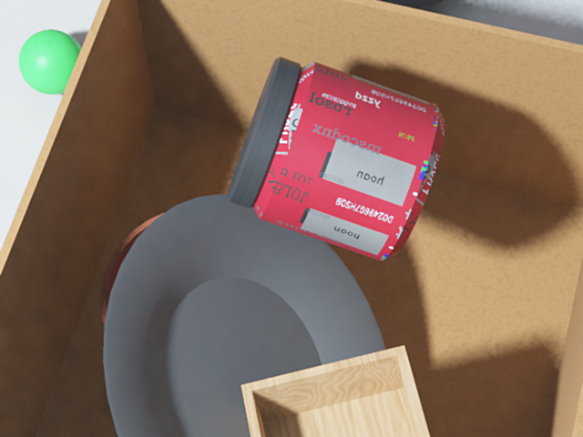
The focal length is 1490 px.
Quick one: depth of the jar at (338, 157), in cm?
75.2 cm
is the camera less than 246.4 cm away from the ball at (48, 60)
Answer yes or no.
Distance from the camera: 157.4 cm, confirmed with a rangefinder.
yes
